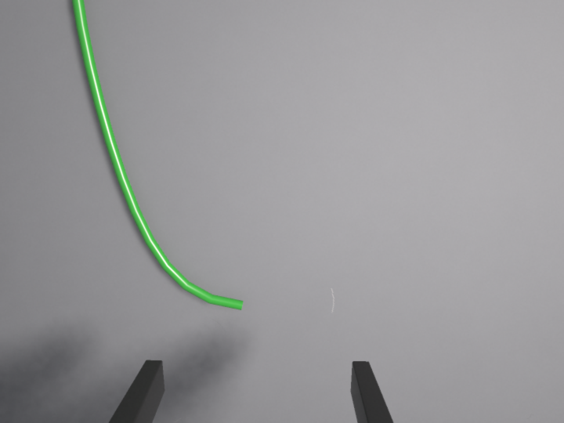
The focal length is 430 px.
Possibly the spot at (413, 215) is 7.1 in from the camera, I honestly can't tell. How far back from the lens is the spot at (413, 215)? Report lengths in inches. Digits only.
9.7
